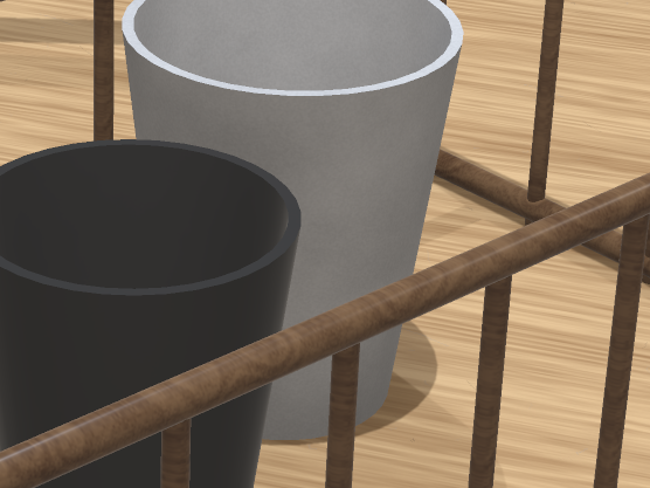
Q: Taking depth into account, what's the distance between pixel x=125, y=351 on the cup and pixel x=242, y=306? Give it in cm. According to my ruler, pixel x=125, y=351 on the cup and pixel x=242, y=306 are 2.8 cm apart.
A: 2.8 cm
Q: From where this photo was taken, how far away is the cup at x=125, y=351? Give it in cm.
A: 53.5 cm
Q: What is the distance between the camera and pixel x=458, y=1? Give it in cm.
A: 94.4 cm
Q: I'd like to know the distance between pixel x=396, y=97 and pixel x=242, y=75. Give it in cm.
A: 8.5 cm
